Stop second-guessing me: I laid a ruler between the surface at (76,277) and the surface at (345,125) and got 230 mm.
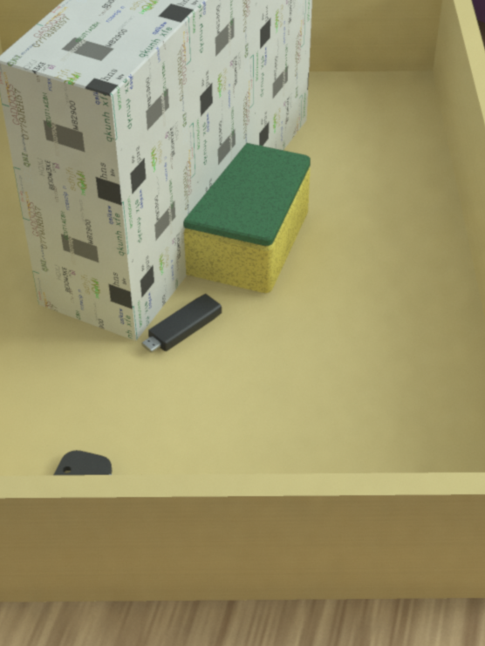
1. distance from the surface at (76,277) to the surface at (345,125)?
230 mm.
